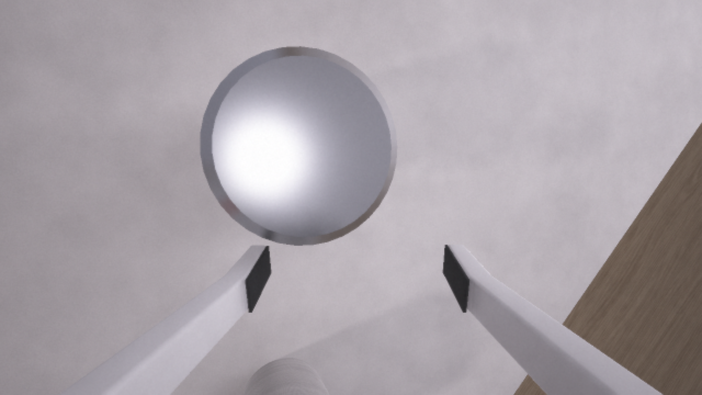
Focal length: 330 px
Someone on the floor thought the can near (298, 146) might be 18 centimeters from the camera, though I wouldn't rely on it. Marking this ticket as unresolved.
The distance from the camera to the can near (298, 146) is 10.5 centimeters.
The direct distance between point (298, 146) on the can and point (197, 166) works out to 13.2 centimeters.
